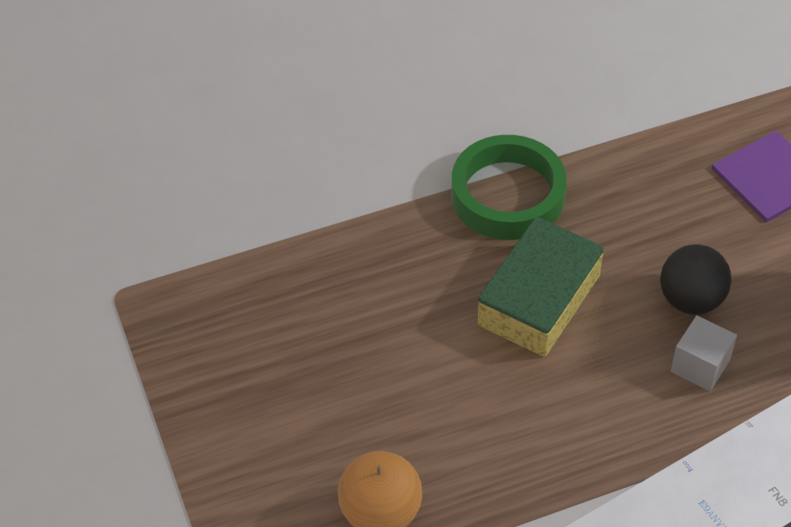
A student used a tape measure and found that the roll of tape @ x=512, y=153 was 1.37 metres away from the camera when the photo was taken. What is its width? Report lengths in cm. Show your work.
Depth ≈ 137.0 cm, as given
Edges: (451, 187), (566, 187)
Apparent size = 566 − 451 = 115 px
Focal length ≈ 1570 px
True size = depth × apparent size / focal length = 137.0 × 115 / 1570 = 10.0 cm
